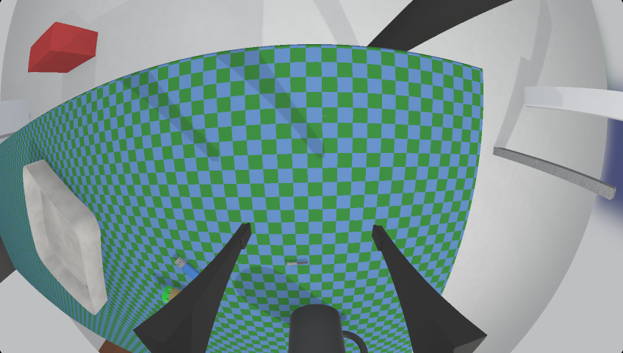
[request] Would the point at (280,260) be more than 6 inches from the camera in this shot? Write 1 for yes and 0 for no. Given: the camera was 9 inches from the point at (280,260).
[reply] 1
